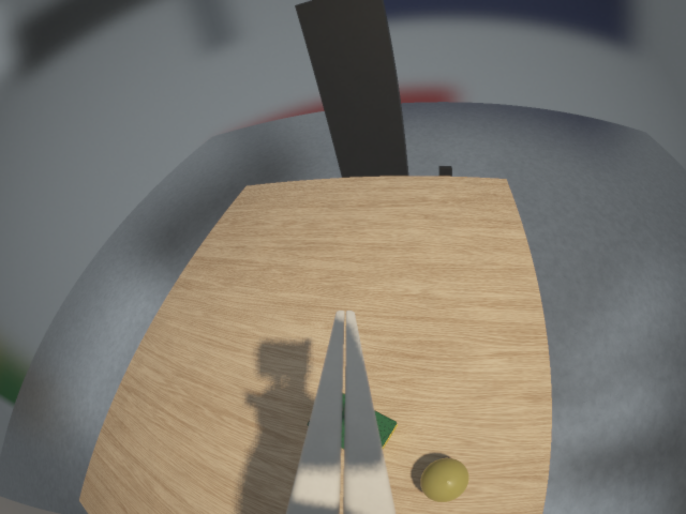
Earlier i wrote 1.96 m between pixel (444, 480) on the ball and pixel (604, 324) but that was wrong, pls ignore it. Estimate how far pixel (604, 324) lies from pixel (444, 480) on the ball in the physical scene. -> ~1.616 m
